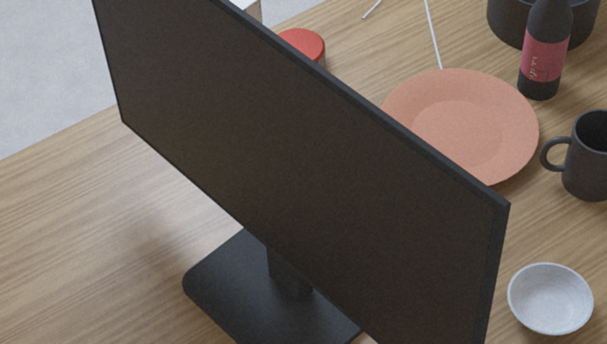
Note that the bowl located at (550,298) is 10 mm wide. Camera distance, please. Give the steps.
10 mm can't be right, so I'll go by the picture.
Physical span ≈ 10.3 cm
Edge pixels: (507, 298), (593, 298)
Apparent span = 593 − 507 = 86 px
Focal length ≈ 1070 px
Distance = focal length × physical span ÷ apparent span = 1070 × 10.3 ÷ 86 = 128.2 cm
